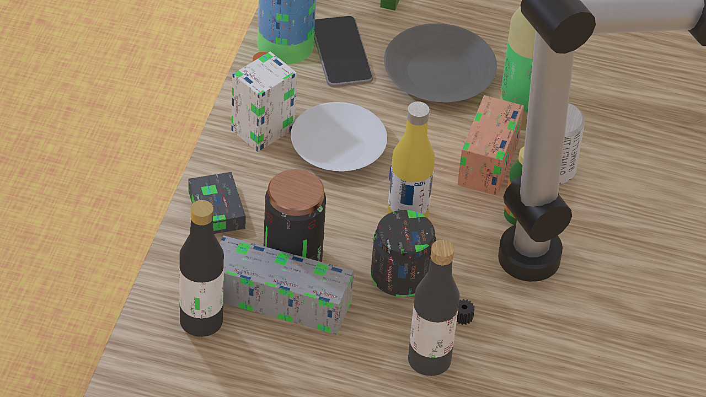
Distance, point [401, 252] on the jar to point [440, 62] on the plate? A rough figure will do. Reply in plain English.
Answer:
Roughly 0.5 metres.
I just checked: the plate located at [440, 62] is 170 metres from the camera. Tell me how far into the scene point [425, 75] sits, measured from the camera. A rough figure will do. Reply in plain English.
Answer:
About 3.6 metres from the camera.
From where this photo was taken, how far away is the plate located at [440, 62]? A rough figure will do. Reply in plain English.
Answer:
I think there's been a mix-up: it looks like 3.6 metres, not 170 metres.
